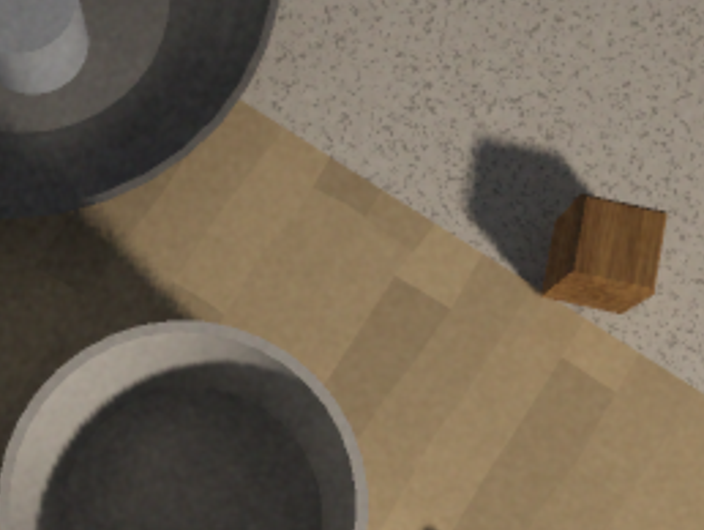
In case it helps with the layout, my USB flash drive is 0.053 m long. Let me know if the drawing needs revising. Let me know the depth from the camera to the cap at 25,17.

0.317 m.

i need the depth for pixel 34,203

0.308 m.

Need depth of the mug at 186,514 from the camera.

0.303 m.

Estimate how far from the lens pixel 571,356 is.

0.341 m.

